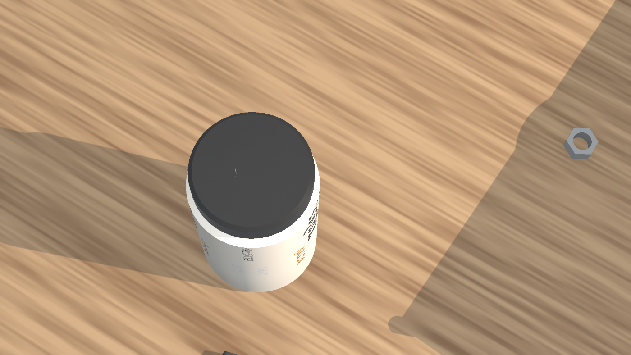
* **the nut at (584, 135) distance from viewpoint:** 63.7 centimetres
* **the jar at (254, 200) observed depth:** 50 centimetres
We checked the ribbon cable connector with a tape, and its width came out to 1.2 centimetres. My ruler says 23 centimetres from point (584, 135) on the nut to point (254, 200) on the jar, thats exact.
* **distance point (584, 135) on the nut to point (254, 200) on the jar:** 23 centimetres
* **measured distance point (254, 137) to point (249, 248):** 5.1 centimetres
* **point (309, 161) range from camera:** 50 centimetres
